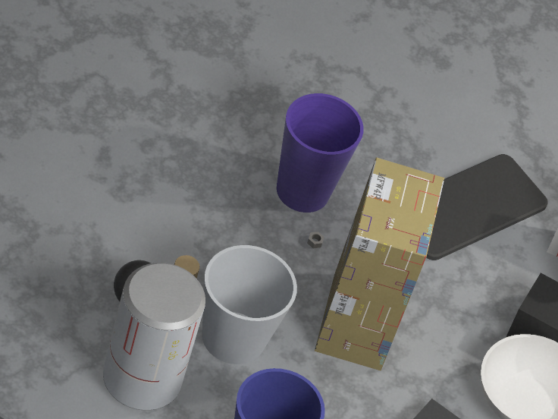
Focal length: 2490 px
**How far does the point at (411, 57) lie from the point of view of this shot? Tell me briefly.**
Roughly 2.36 metres from the viewpoint.

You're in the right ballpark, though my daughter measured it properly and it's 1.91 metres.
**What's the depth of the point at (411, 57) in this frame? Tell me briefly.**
1.91 metres.

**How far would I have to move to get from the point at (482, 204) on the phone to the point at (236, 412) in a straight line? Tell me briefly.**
0.32 metres

